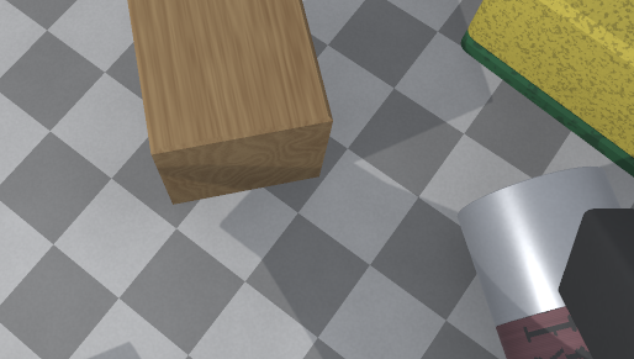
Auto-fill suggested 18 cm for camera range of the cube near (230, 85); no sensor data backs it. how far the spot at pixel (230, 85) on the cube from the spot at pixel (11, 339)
8.1 cm
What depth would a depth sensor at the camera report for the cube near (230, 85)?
14.1 cm
